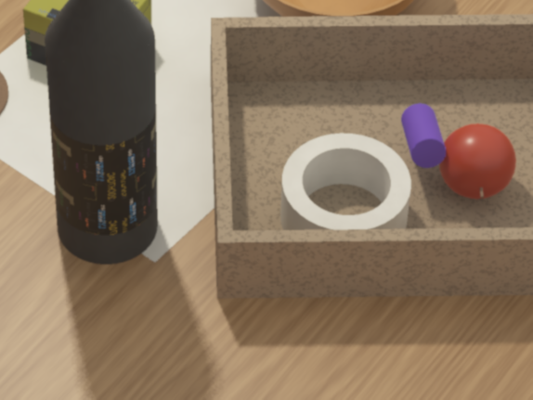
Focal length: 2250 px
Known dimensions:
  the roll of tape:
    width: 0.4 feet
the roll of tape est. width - 0.4 feet
